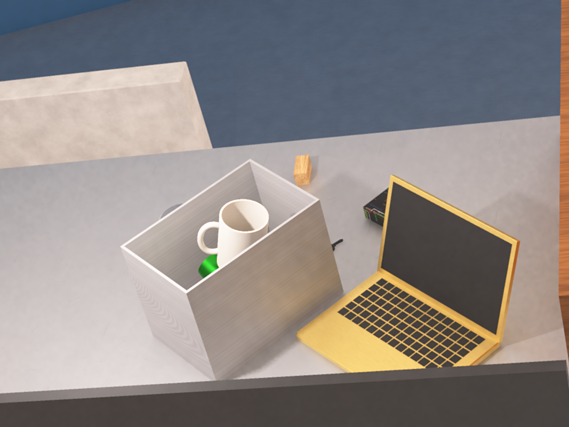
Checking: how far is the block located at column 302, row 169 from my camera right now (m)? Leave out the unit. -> 3.29
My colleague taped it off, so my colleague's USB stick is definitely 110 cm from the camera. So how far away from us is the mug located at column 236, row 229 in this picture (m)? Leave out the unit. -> 2.95
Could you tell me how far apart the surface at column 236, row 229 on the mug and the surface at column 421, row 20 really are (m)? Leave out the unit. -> 2.24
